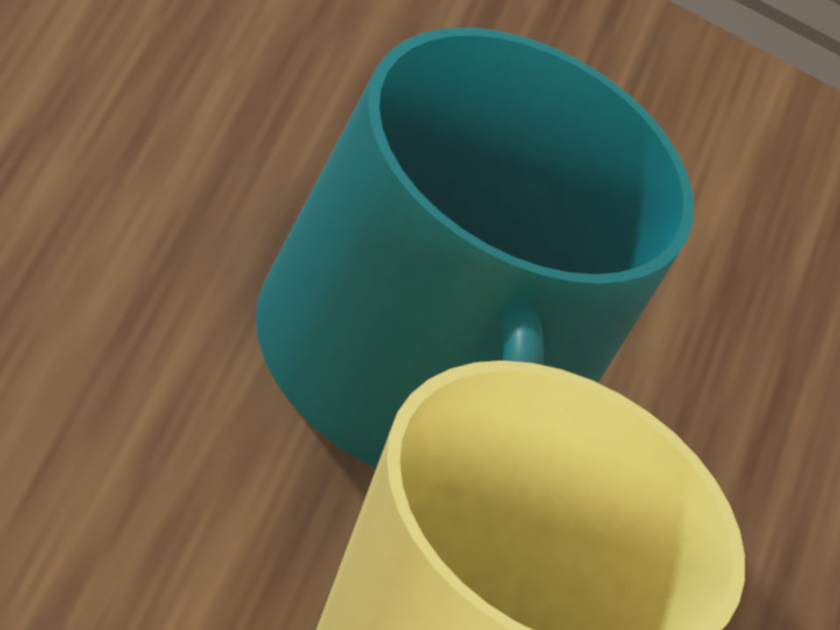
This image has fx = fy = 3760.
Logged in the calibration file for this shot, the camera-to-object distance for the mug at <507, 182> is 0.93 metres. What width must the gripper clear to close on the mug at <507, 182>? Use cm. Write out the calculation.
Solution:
Depth = 93.0 cm (as stated)
Endpoints: (323, 170), (617, 351)
Size in the image = √((617 - 323)² + (351 - 170)²) = 345 px
Actual size = depth × size in the image / focal length = 93.0 × 345 / 3760 = 8.5 cm
